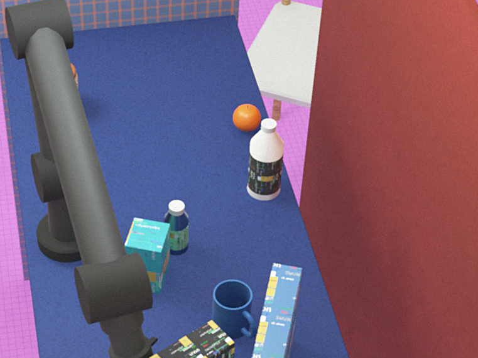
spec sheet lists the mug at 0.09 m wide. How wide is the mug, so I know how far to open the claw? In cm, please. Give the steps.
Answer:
Actual size = 9.0 cm (your figure)
So the width is 9.0 cm.
